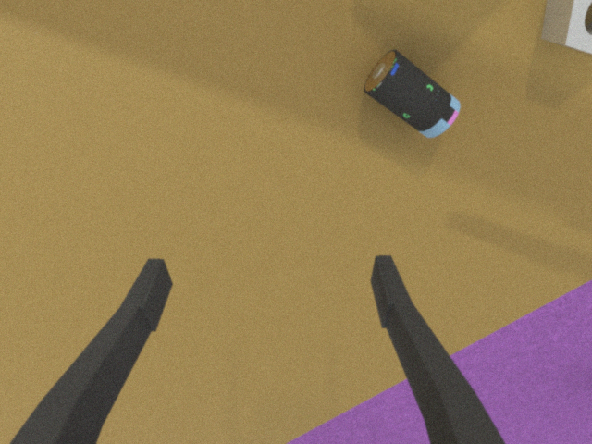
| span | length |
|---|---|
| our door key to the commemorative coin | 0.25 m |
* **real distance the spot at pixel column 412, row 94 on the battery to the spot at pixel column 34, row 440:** 0.2 m
